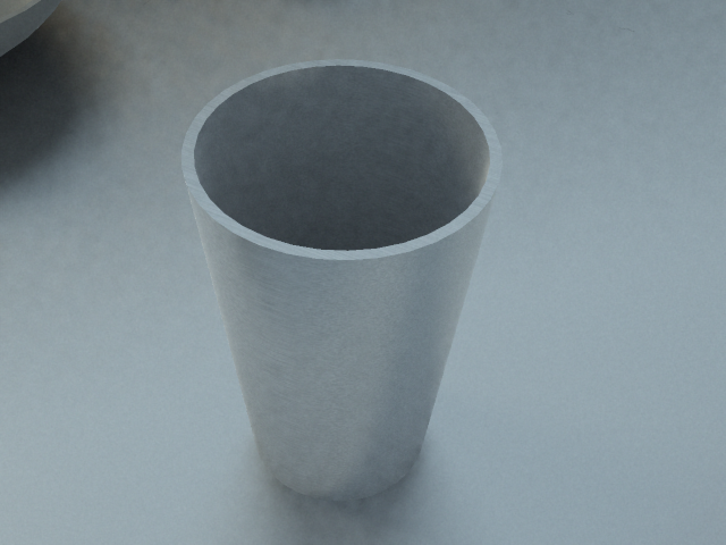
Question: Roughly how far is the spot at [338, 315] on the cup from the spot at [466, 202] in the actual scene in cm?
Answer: Approx. 5.4 cm

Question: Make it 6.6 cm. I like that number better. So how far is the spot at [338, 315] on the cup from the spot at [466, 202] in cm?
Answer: Approx. 5.4 cm

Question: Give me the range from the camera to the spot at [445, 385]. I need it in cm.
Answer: Approx. 34.3 cm

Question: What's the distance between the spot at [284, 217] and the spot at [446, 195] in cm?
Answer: Approx. 5 cm

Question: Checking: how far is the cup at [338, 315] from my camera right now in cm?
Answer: Approx. 23.7 cm

